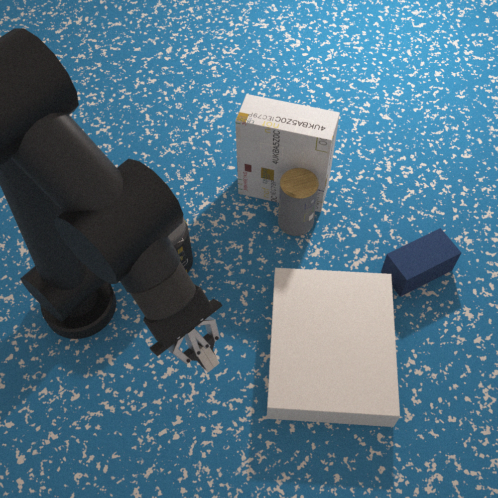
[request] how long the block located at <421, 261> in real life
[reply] 11.9 centimetres
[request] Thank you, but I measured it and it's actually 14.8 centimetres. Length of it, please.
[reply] 14.8 centimetres
